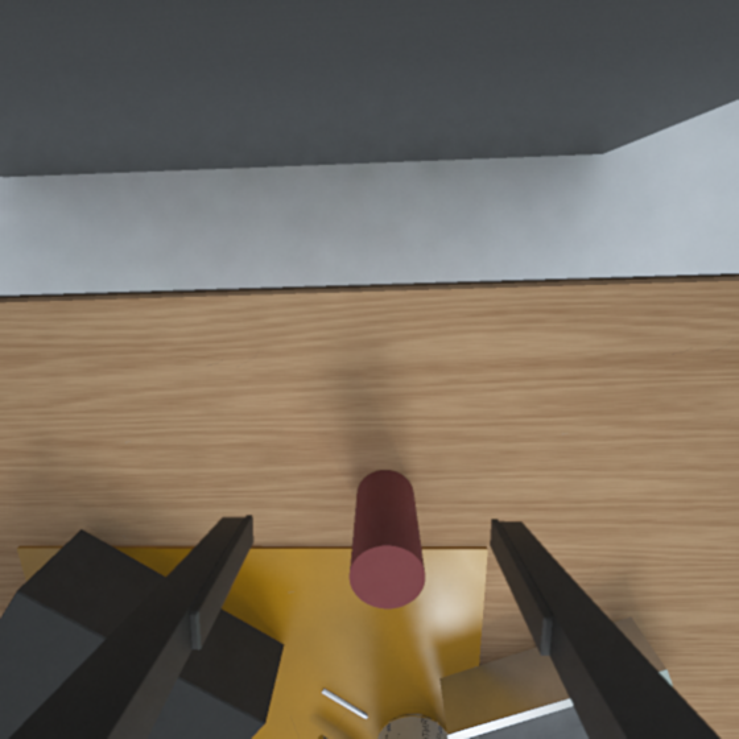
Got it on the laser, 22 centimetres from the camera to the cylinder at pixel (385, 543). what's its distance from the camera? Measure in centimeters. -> 22
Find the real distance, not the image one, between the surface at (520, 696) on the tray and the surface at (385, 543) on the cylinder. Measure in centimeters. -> 19
